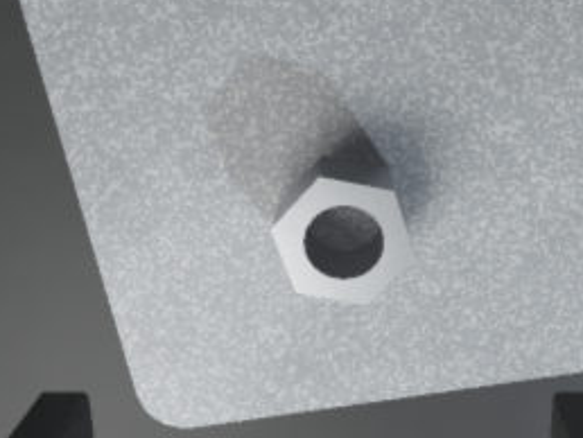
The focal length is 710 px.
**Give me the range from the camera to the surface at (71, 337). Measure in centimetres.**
Its depth is about 25.9 cm.

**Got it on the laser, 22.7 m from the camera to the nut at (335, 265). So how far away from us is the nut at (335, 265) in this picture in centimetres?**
Roughly 22.7 cm. The 22.7 m figure must have the wrong number or unit.

